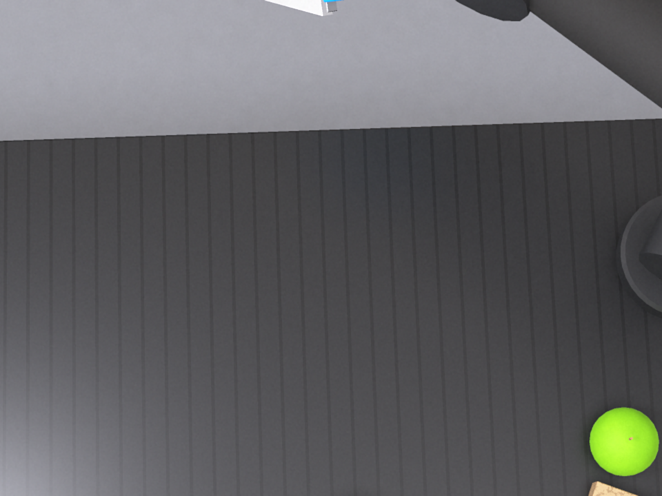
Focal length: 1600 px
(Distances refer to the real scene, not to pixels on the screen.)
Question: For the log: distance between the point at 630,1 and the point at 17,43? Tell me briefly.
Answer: Roughly 1.54 metres in a straight line.

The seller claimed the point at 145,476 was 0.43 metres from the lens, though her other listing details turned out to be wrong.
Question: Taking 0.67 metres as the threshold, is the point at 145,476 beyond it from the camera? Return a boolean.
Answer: True

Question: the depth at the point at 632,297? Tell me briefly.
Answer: Around 1.62 metres.

